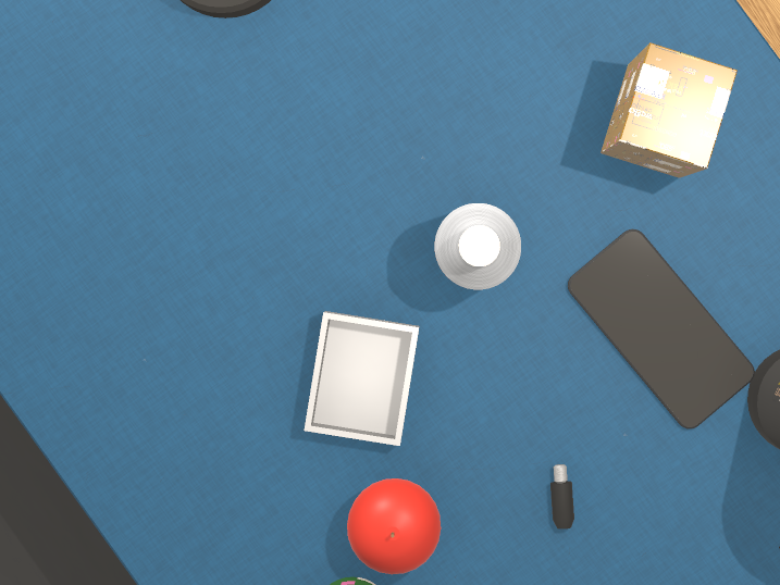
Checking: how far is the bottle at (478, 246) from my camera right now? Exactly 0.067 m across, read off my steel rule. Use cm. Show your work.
Physical span ≈ 6.7 cm (from the question)
Edge pixels: (435, 246), (520, 246)
Span in the image = 520 − 435 = 85 px
Focal length ≈ 1590 px
Distance from the camera = focal length × physical span ÷ span in the image = 1590 × 6.7 ÷ 85 = 125.3 cm
